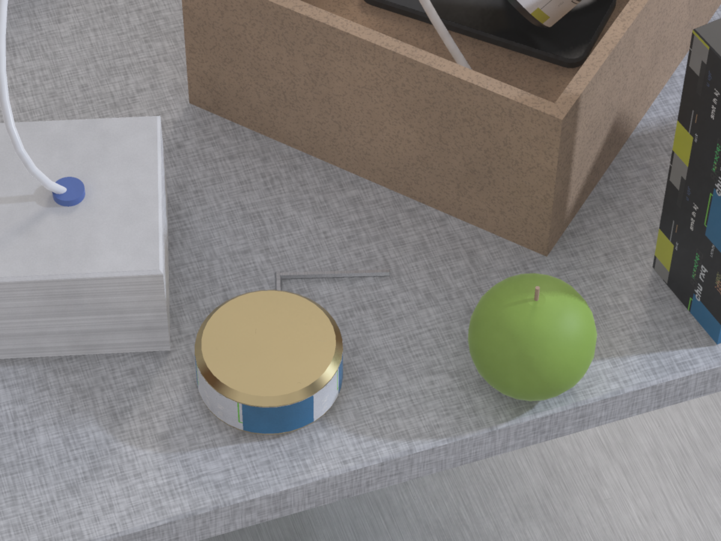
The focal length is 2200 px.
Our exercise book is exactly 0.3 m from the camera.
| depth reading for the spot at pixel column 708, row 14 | 1.47 m |
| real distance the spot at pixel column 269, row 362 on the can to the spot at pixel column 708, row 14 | 0.43 m |
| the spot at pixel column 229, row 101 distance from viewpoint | 1.4 m |
